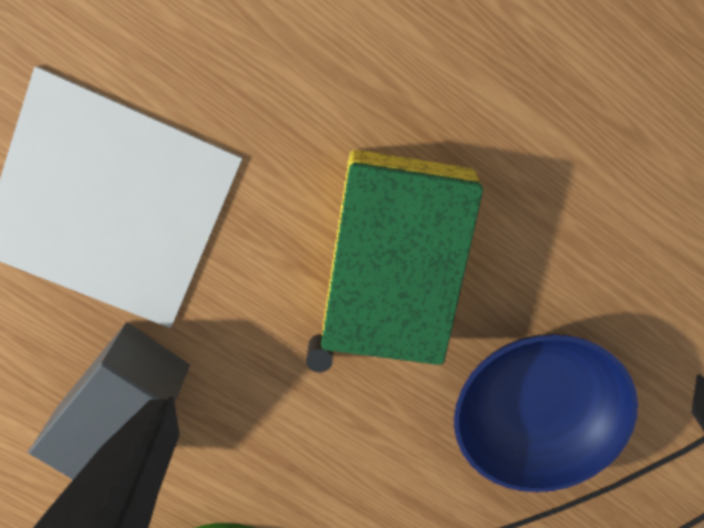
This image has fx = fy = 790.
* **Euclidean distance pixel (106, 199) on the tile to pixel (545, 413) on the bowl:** 0.281 m.
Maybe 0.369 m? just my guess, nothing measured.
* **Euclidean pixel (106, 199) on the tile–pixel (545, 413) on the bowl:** 0.281 m.
